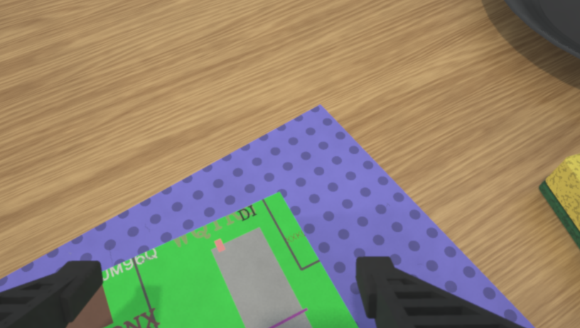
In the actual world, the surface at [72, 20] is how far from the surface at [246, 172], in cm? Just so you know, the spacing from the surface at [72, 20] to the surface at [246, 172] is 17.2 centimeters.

17.2 centimeters

